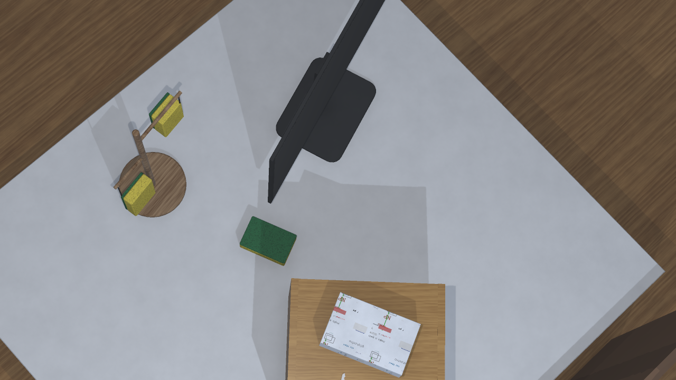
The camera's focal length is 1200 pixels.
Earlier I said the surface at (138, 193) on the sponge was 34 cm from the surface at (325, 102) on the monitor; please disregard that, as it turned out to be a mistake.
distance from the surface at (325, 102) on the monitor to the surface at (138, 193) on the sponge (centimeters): 46
